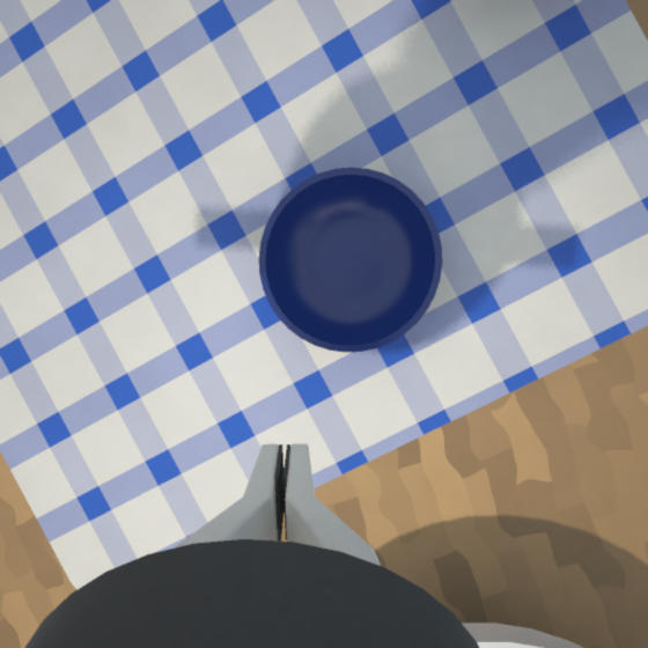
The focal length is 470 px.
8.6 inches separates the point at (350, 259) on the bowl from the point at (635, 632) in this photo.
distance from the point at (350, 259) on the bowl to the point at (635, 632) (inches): 8.6
